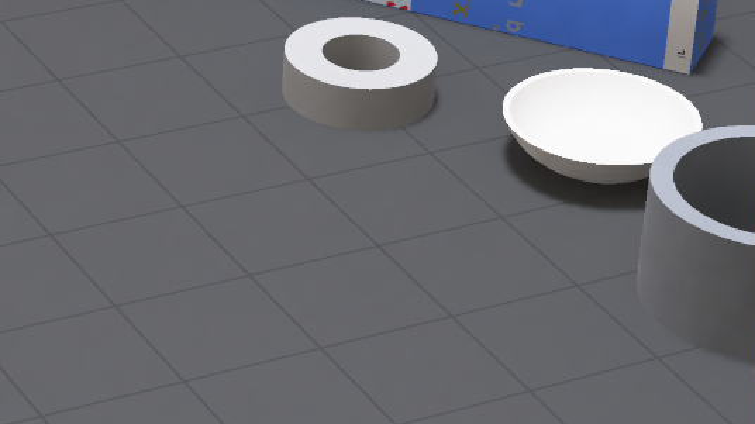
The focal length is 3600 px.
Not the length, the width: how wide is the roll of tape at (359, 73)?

about 6 centimetres

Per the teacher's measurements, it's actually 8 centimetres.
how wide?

8 centimetres

